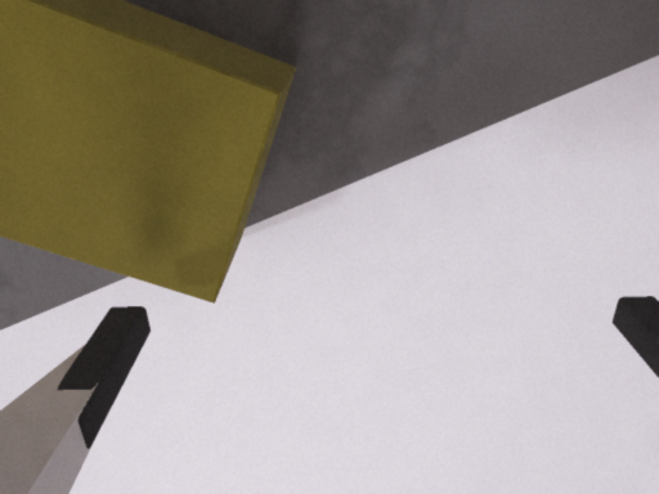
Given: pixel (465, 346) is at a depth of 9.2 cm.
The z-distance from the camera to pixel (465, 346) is 9.2 cm.
